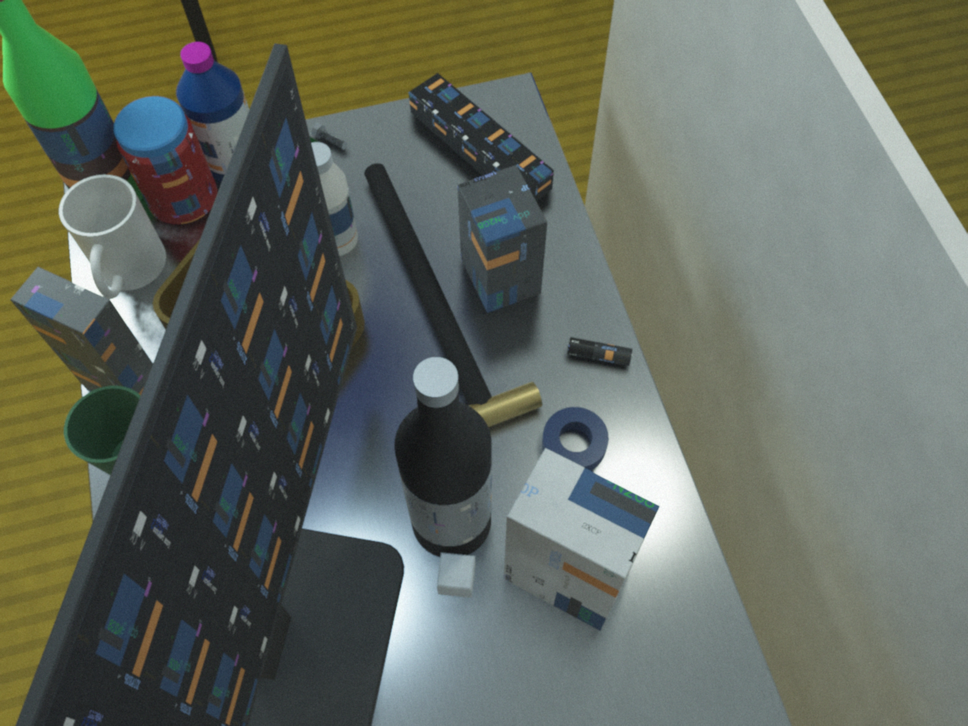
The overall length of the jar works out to 14 cm.
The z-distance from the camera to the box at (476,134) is 108 cm.
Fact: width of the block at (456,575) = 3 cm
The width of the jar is 7 cm.
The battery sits 90 cm from the camera.
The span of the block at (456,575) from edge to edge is 3 cm.
